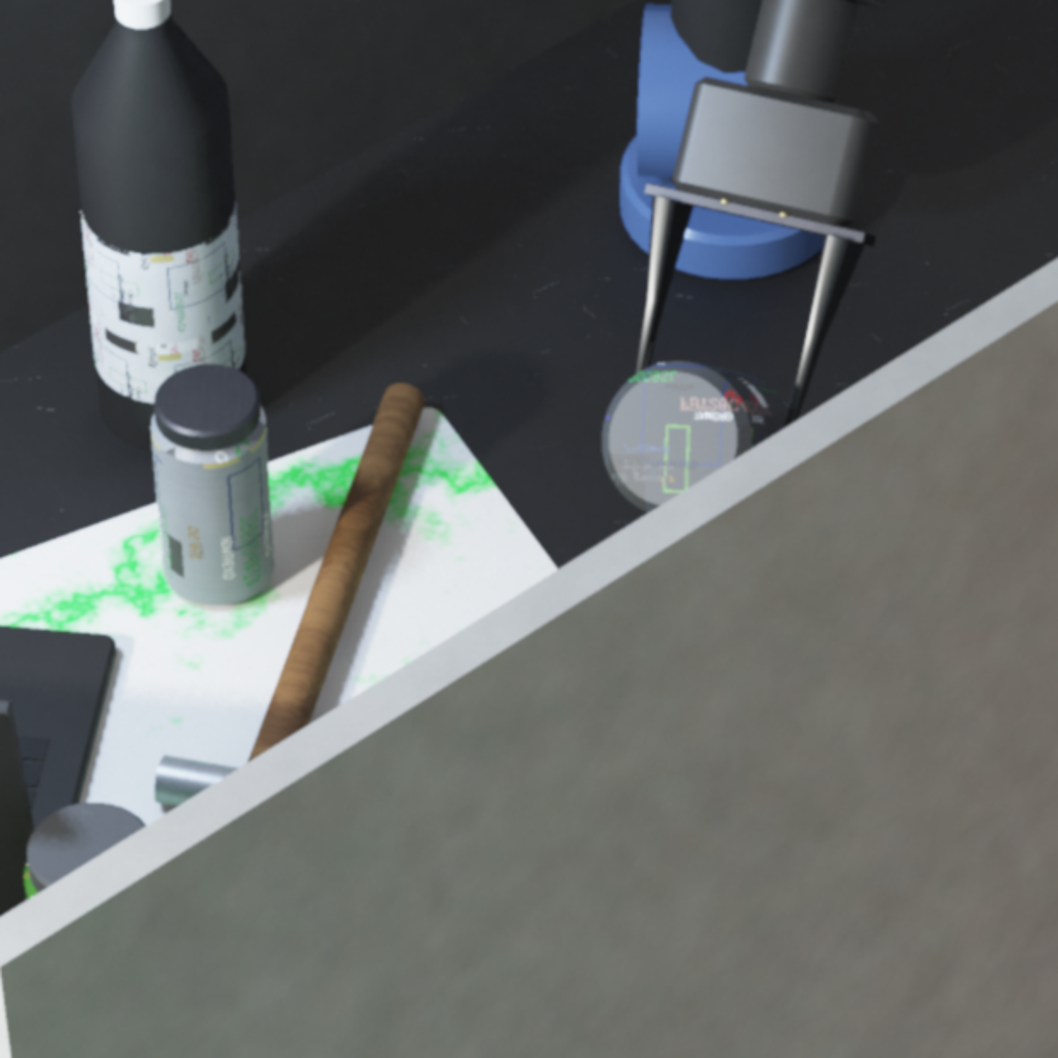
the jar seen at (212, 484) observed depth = 2.5 metres
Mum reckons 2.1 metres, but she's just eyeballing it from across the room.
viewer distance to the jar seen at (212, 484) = 2.5 metres
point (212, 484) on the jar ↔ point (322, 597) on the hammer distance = 0.1 metres
